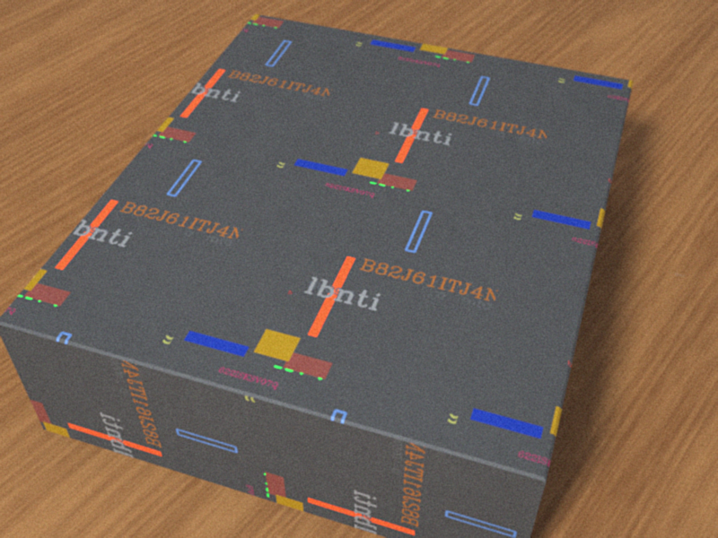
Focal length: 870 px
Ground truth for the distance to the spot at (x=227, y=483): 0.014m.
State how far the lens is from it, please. That 0.014m doesn't fit this picture. I'd estimate 0.29m.
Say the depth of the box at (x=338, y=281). approx. 0.278m
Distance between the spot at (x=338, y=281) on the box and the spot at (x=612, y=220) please approx. 0.162m
